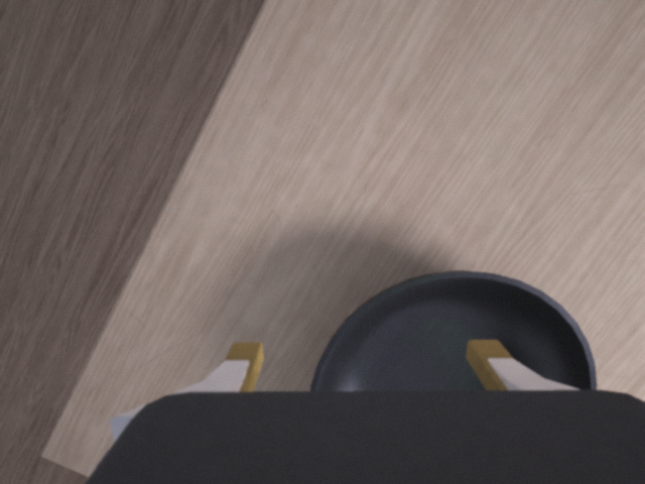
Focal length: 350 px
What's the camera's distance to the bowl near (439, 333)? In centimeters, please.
20.7 cm.
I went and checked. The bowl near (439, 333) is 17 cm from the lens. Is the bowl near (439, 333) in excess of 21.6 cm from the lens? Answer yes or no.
No.
